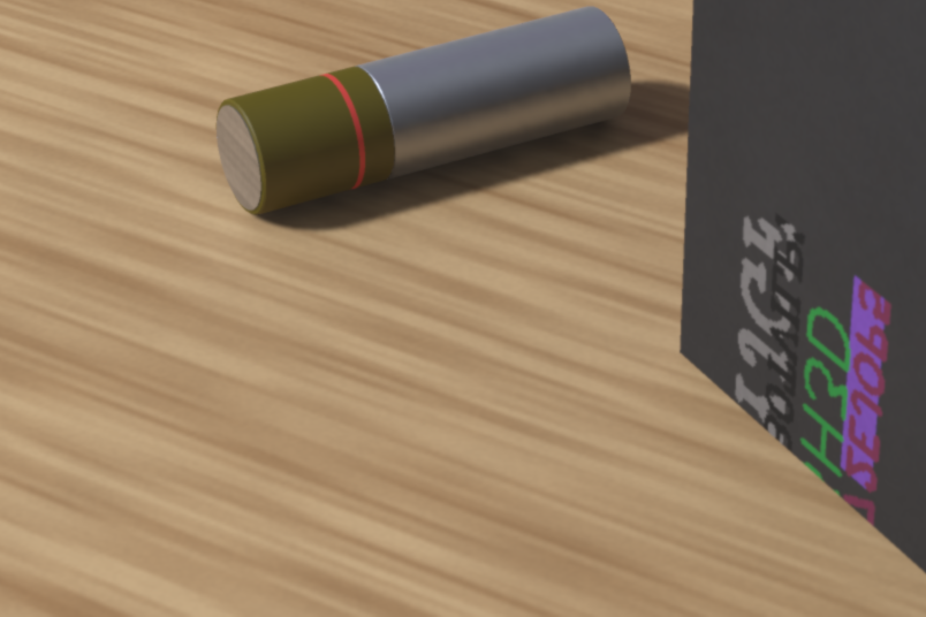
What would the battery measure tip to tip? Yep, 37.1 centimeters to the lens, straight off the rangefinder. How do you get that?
Distance ≈ 37.1 cm (from the question)
Opposite edges: (221, 162), (625, 52)
Apparent span = √((625 - 221)² + (162 - 52)²) = 419 px
Focal length ≈ 3060 px
True span = distance · apparent span / focal length = 37.1 · 419 / 3060 = 5.1 cm
